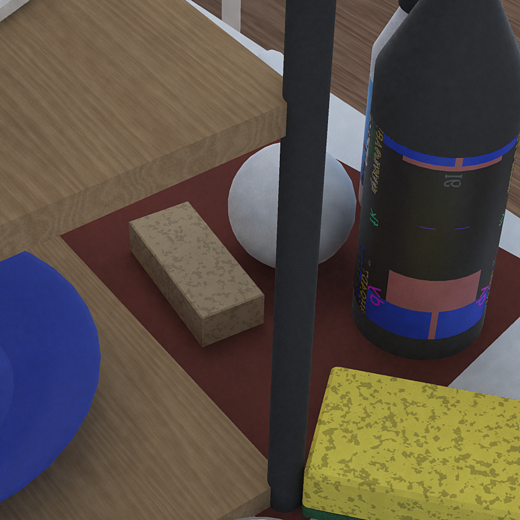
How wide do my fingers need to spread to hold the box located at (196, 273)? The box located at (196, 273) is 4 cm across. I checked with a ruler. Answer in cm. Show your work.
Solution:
True size = 4.0 cm, as given
No estimate is needed, so the answer is 4.0 cm.
